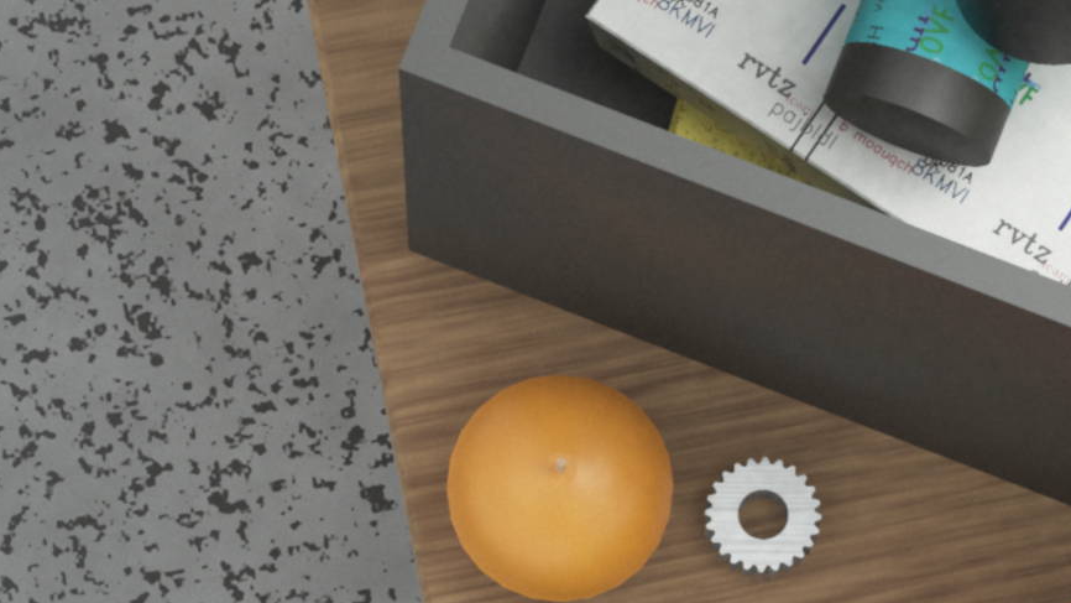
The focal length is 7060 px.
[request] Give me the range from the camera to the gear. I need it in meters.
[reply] About 2.02m.
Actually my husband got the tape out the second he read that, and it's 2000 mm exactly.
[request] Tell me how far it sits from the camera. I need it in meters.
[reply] 2m.
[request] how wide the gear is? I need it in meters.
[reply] About 0.03m.
